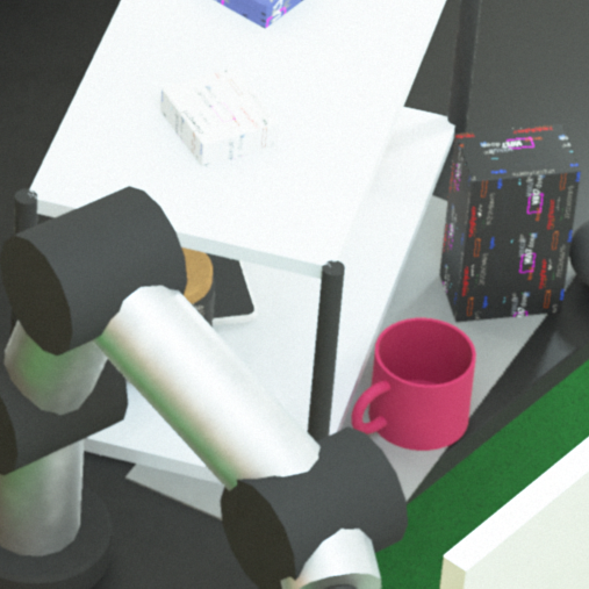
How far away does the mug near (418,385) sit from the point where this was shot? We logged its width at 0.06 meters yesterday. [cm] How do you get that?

Physical span = 6.0 cm (your figure)
Endpoints: (373, 367), (470, 401)
Span in pixels = √((470 − 373)² + (401 − 367)²) = 103 px
Focal length ≈ 4810 px
Distance = focal length × physical span ÷ span in pixels = 4810 × 6.0 ÷ 103 = 280.2 cm
